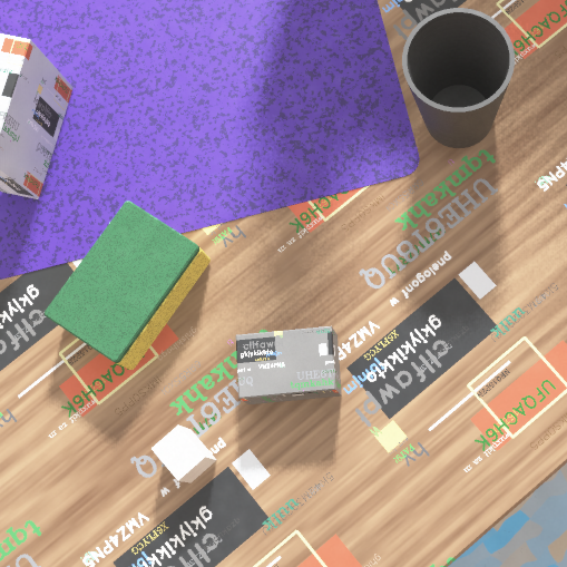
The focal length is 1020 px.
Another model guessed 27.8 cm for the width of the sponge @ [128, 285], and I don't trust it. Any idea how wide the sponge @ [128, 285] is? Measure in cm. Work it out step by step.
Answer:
Depth ≈ 67.1 cm
Edge pixels: (86, 255), (171, 315)
Size in pixels = sqrt((171 - 86)^2 + (315 - 255)^2) = 104 px
Real size = depth * size in pixels / focal length = 67.1 * 104 / 1020 = 6.8 cm
